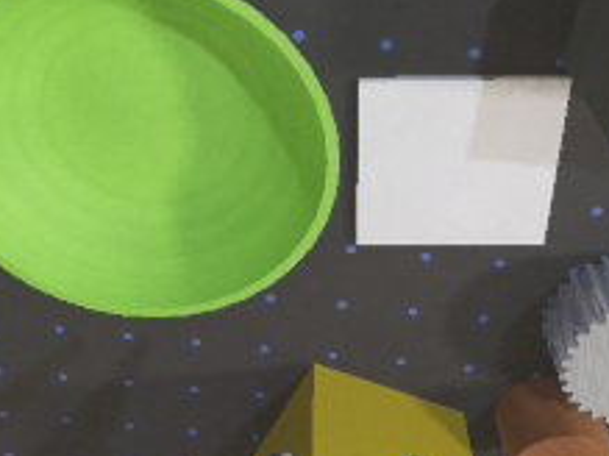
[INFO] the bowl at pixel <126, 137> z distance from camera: 213mm
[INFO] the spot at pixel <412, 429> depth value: 271mm
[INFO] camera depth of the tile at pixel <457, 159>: 218mm
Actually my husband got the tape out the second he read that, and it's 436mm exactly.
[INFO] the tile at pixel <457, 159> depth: 436mm
